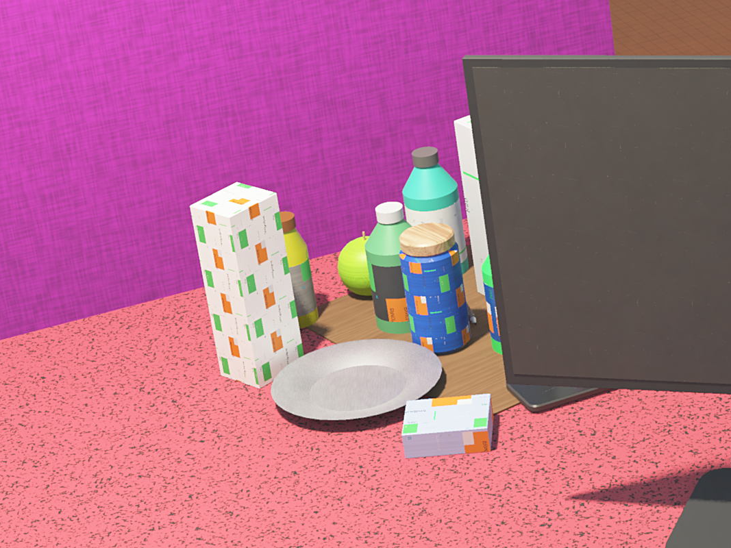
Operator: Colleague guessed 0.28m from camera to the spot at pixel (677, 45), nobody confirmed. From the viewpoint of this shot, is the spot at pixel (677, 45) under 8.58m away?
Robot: yes
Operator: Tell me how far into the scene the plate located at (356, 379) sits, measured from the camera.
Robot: Its depth is about 3.04m.
